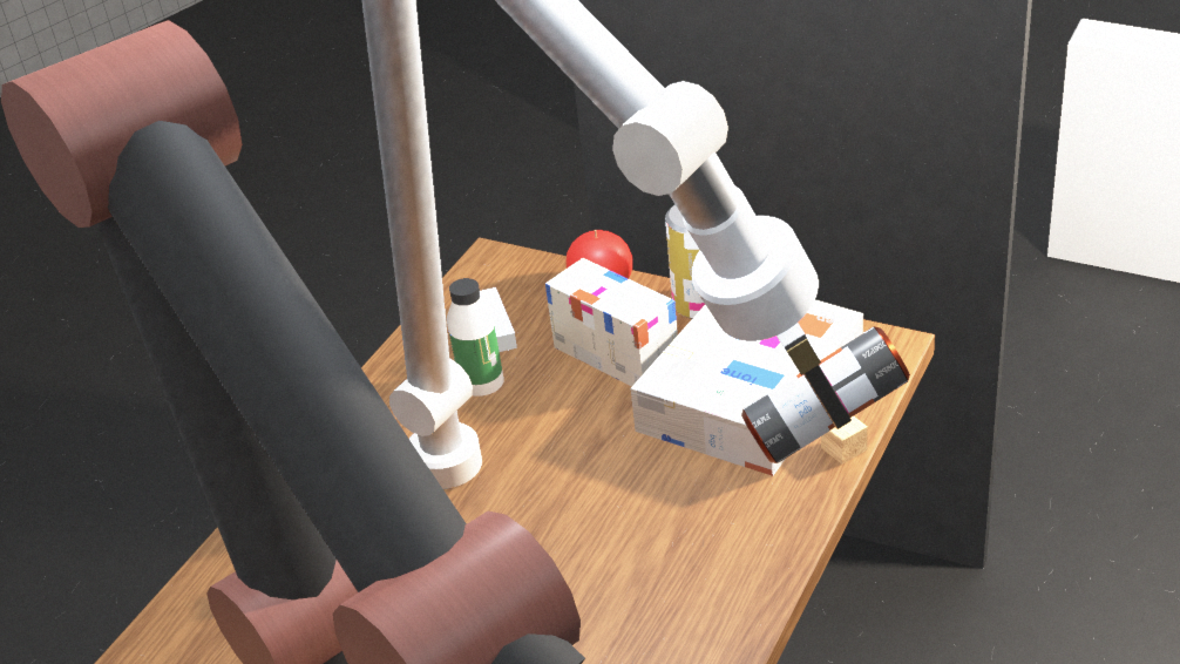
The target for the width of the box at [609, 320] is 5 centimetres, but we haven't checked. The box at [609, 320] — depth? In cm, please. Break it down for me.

Real size ≈ 14.2 cm
Edge pixels: (547, 290), (665, 349)
Apparent size = √((665 - 547)² + (349 - 290)²) = 132 px
Focal length ≈ 1680 px
Distance from the camera = focal length × real size / apparent size = 1680 × 14.2 / 132 = 180.7 cm
